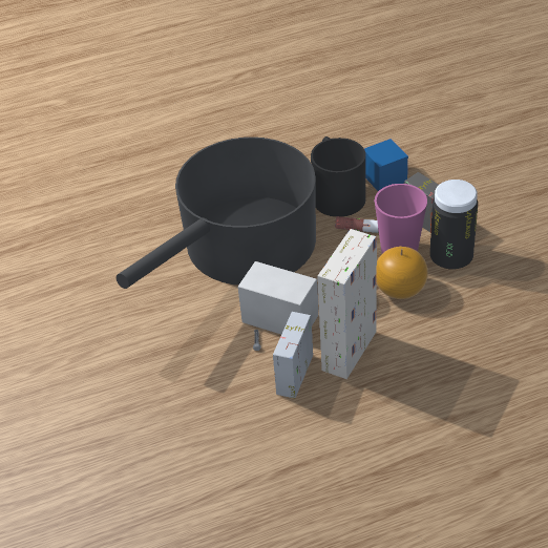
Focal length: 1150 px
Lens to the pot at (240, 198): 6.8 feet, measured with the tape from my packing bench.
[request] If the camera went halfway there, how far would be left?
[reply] 3.4 feet.
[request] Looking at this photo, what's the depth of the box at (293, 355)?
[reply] 5.5 feet.
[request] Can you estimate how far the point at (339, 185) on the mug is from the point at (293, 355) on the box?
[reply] 1.4 feet.
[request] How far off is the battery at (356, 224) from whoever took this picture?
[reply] 6.5 feet.
